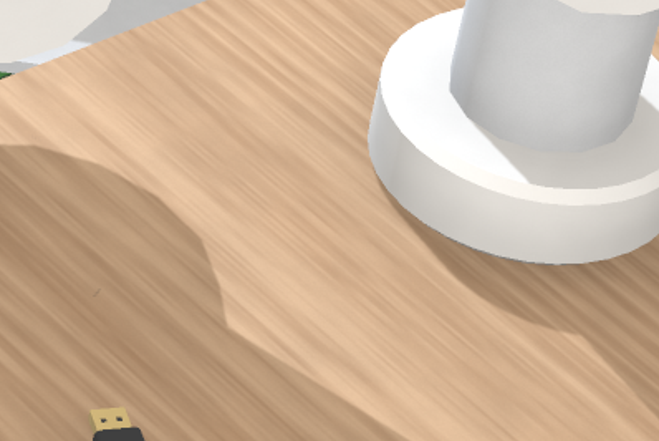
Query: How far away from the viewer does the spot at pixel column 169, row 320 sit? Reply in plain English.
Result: Seen from the camera, the spot at pixel column 169, row 320 lies at a depth of 1.24 meters.
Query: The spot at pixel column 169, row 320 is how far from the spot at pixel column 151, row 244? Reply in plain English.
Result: The vector from the spot at pixel column 151, row 244 to the spot at pixel column 169, row 320 has a length of 0.04 meters.
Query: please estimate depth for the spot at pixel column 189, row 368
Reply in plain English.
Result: The spot at pixel column 189, row 368 is at a depth of 1.22 meters.
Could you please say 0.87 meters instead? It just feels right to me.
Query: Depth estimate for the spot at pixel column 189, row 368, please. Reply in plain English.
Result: The distance from the camera to the spot at pixel column 189, row 368 is 1.22 meters.
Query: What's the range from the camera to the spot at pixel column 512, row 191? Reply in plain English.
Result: The spot at pixel column 512, row 191 is at a depth of 1.27 meters.
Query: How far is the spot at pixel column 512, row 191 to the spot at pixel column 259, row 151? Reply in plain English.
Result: The spot at pixel column 512, row 191 and the spot at pixel column 259, row 151 are 0.1 meters apart.
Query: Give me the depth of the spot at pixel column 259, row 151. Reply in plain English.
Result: The spot at pixel column 259, row 151 has a depth from the camera of 1.32 meters.
